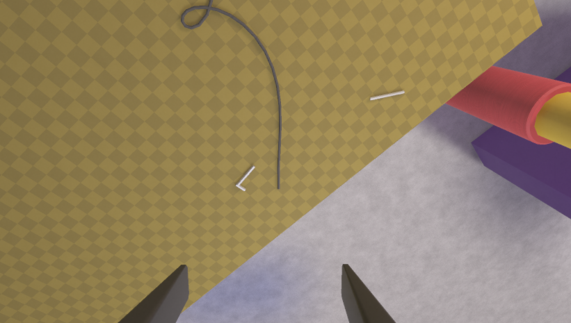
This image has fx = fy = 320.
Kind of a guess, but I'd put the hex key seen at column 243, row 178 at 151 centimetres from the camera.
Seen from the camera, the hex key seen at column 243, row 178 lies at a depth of 43 centimetres.
